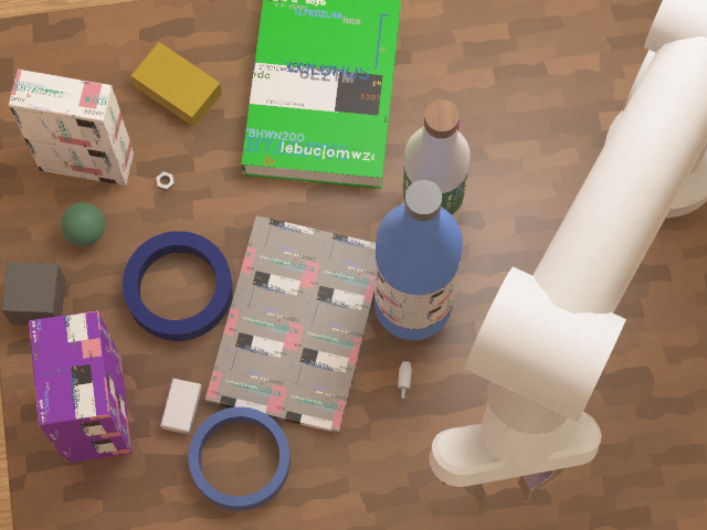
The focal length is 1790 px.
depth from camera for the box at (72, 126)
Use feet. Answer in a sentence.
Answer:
I'd say 5.4 feet.
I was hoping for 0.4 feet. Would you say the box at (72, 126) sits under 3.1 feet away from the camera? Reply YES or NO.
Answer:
NO
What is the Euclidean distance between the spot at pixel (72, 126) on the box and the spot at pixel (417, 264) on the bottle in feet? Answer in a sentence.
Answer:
My estimate is 1.2 feet.
